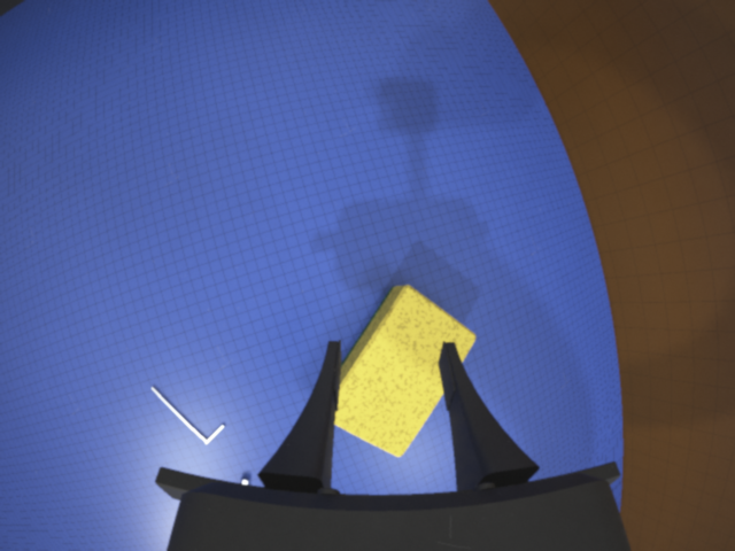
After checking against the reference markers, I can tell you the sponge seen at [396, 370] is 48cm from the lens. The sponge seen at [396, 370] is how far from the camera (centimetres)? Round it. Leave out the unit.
48
